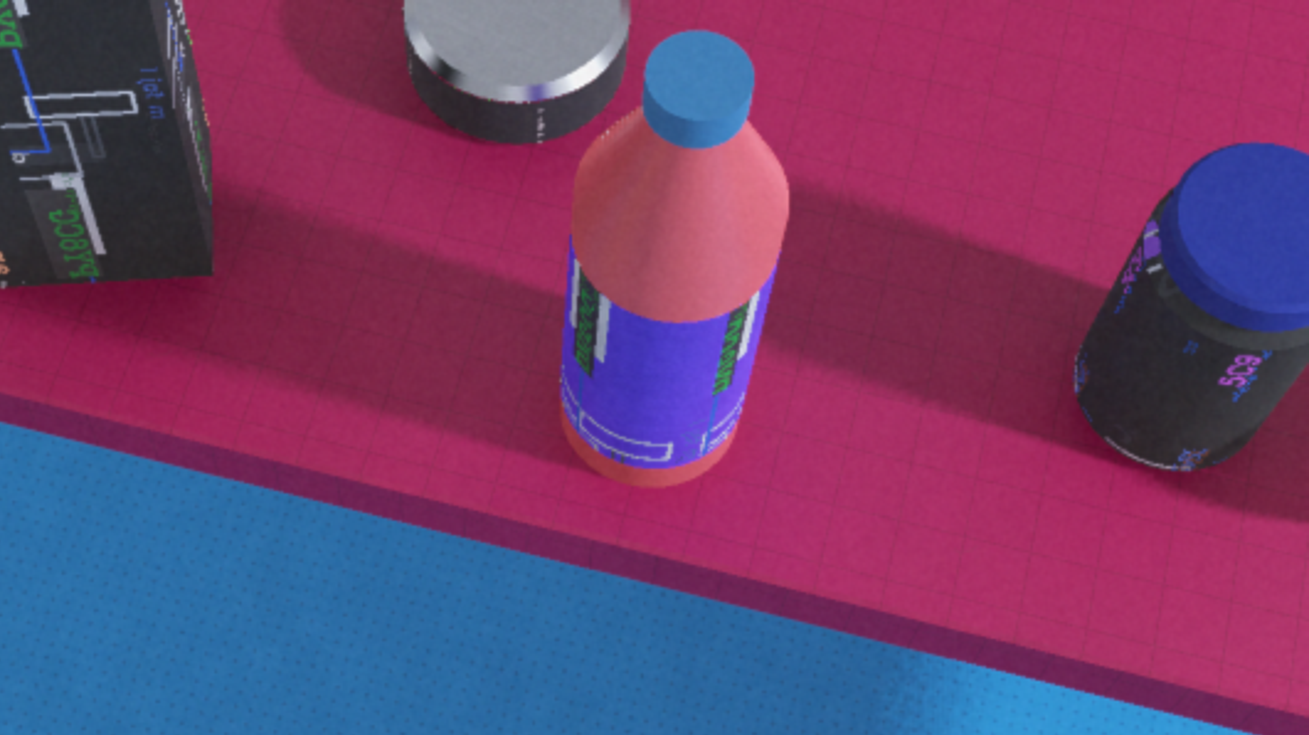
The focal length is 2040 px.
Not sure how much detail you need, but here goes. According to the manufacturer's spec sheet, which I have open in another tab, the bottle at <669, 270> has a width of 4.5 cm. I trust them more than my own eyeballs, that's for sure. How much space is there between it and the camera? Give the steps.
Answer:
True size ≈ 4.5 cm (from the question)
Opposite edges: (571, 251), (775, 266)
Size in the image = √((775 − 571)² + (266 − 251)²) = 205 px
Depth = focal length × true size / size in the image = 2040 × 4.5 / 205 = 44.8 cm
